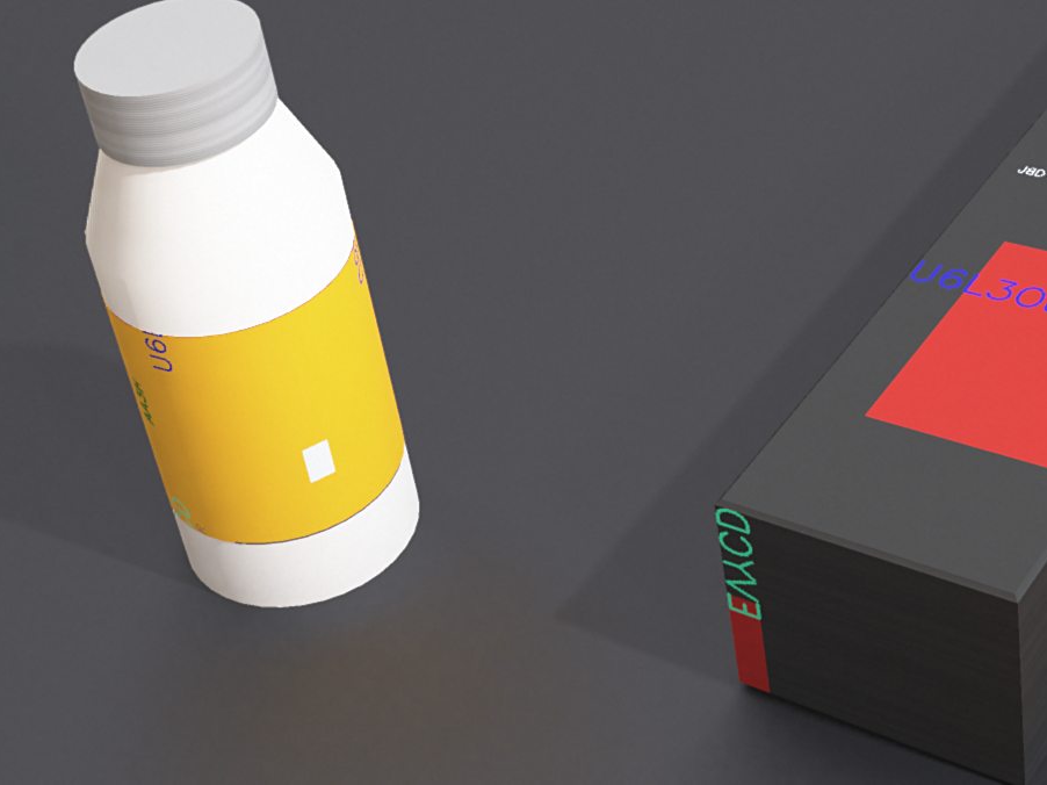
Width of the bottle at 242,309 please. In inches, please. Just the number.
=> 1.7
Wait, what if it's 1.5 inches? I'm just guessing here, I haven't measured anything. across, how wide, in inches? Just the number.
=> 1.7
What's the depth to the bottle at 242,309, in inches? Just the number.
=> 14.3
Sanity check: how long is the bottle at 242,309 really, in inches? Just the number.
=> 4.2
